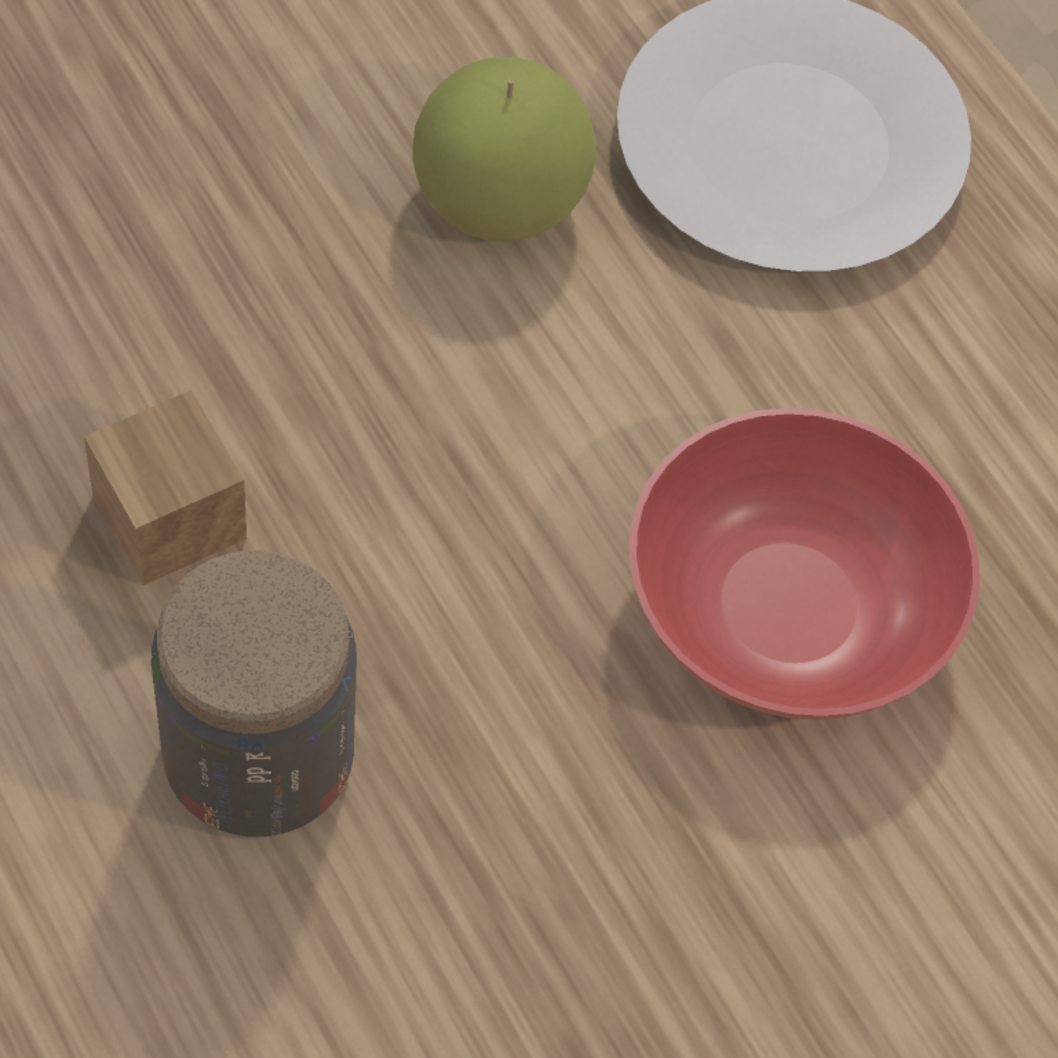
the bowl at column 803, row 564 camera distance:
115.2 cm
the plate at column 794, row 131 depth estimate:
126.7 cm
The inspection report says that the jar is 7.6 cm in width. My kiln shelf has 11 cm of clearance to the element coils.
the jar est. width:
7.6 cm
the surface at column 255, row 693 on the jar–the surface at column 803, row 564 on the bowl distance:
27.9 cm
